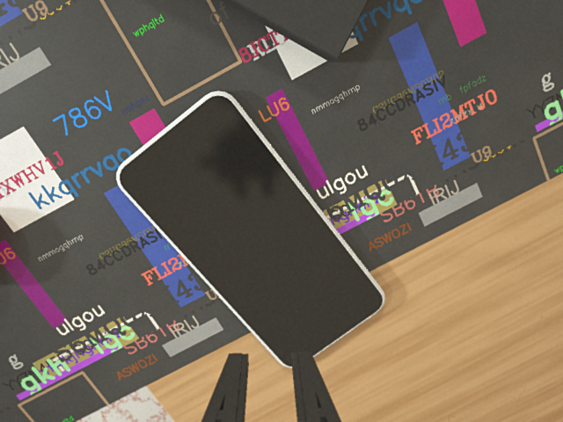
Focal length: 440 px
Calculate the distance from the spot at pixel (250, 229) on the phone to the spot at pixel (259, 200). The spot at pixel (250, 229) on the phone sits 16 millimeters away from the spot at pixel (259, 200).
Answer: 16 millimeters.
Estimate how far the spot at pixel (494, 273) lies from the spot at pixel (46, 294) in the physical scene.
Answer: ~256 millimeters.
